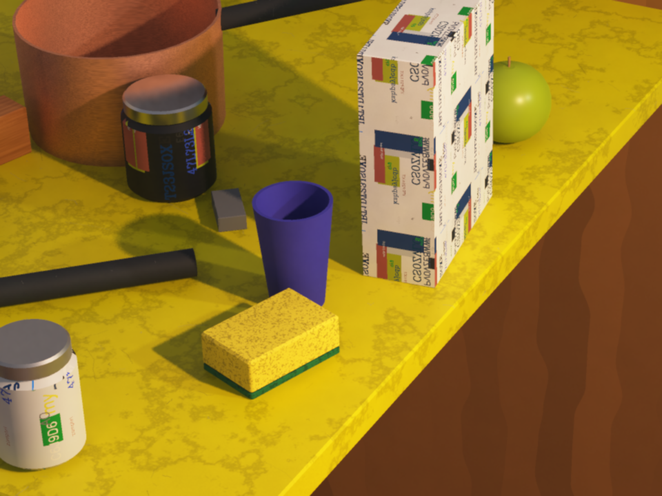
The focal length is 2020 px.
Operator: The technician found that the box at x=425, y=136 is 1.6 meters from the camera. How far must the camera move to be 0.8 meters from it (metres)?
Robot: 0.8 meters
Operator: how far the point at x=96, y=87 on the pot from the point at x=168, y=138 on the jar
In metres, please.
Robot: 0.1 meters
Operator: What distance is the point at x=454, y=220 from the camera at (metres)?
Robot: 1.7 meters
